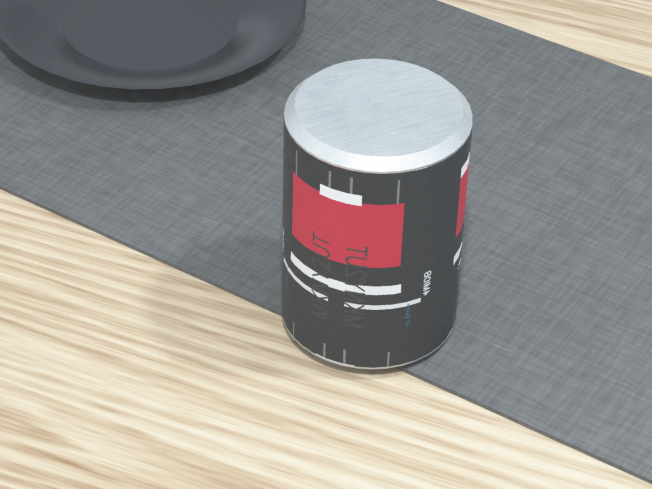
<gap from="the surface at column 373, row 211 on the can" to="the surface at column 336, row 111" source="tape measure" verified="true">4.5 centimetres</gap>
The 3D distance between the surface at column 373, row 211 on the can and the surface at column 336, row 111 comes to 4.5 centimetres.
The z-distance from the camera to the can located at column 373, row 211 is 78.3 centimetres.
